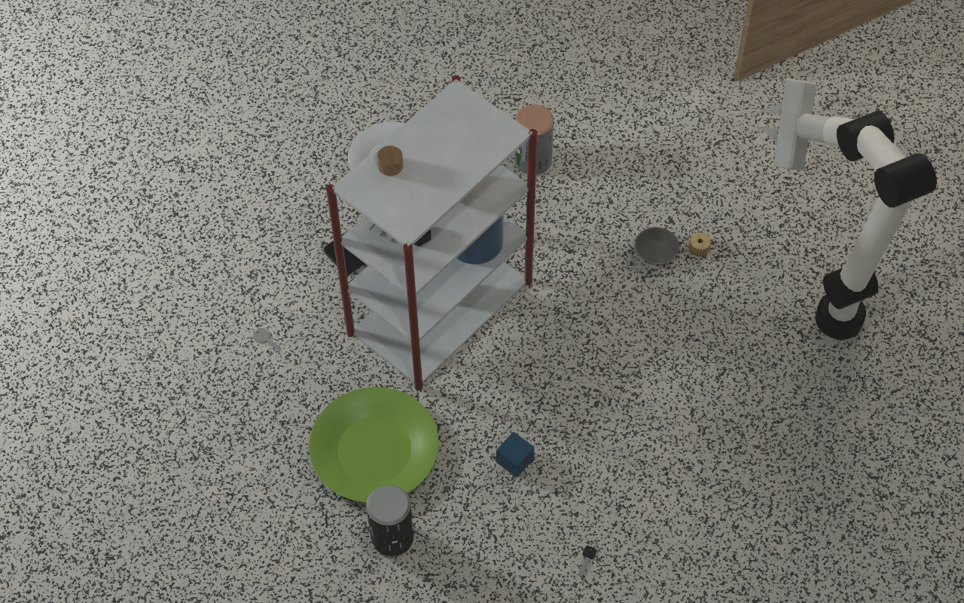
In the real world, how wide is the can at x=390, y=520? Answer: 6 centimeters
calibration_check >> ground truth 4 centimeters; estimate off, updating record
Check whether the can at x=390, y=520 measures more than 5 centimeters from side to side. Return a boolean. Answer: False
